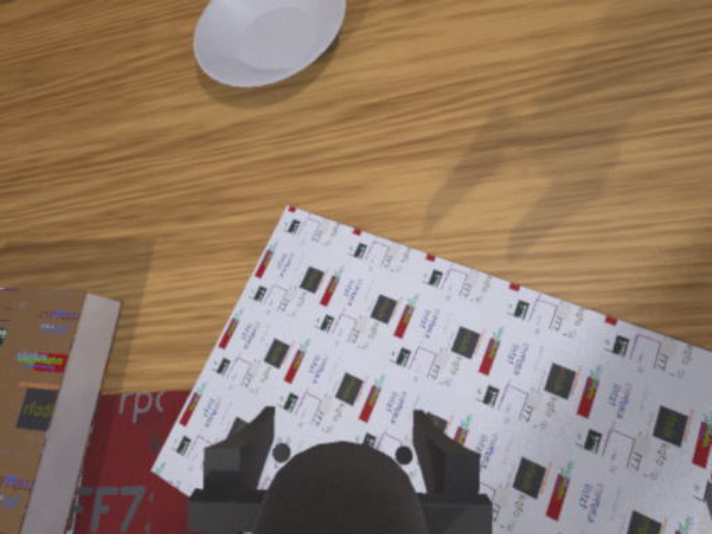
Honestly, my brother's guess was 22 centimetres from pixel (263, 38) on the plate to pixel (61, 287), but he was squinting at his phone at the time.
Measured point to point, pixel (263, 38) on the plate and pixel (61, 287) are 28.6 centimetres apart.
